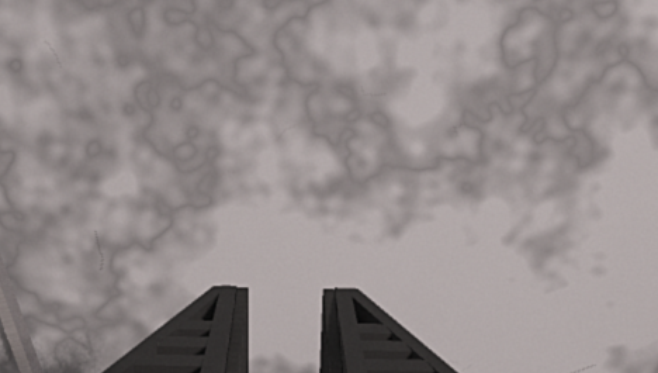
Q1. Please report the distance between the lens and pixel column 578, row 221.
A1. ~19.4 cm

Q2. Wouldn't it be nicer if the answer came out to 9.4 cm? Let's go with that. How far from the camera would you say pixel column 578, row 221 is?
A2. ~19.4 cm

